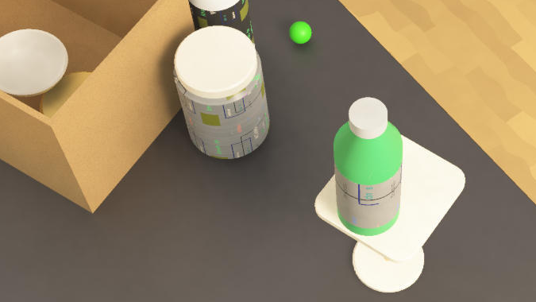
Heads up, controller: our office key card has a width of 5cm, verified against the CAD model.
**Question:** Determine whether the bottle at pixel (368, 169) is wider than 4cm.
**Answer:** yes

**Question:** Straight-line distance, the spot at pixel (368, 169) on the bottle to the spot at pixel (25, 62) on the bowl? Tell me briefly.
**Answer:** Close to 51cm.

